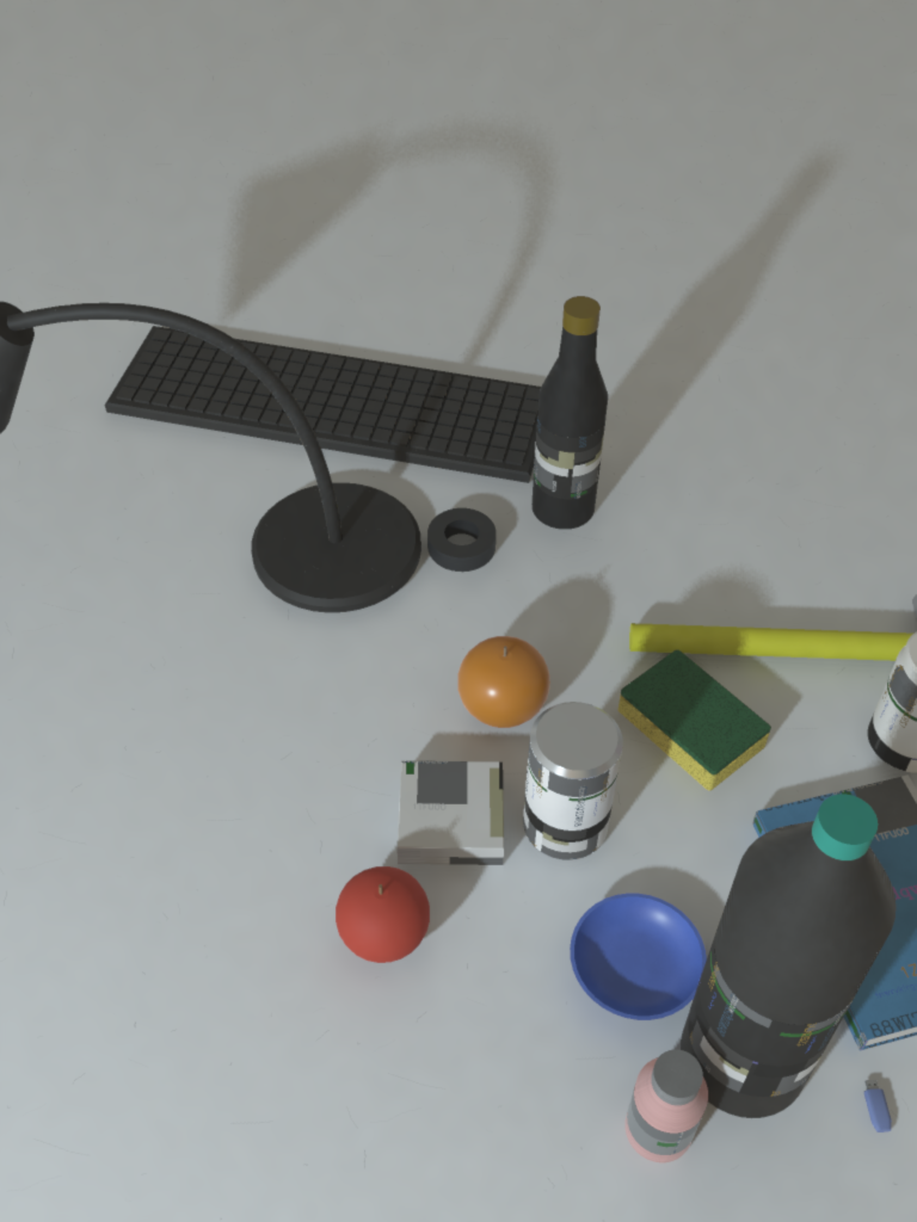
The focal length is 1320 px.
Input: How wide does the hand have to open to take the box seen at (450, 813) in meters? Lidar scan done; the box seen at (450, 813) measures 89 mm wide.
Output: You said it's 0.089 m.
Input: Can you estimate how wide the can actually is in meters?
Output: 0.071 m wide.
